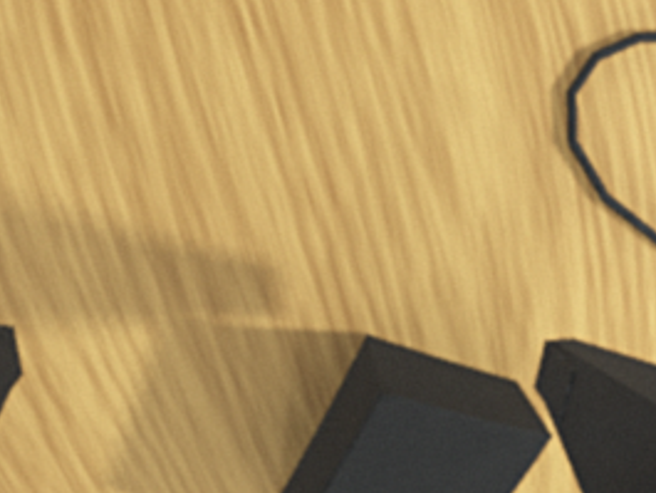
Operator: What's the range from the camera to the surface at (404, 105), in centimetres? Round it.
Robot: Roughly 13 cm.
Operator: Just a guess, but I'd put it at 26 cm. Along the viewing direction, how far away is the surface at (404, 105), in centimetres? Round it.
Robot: Roughly 13 cm.
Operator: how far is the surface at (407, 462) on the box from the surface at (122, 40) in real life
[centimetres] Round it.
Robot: Roughly 12 cm.
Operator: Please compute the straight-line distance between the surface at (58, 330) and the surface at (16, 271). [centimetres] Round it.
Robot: Roughly 2 cm.
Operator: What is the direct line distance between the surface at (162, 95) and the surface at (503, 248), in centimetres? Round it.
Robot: Roughly 9 cm.
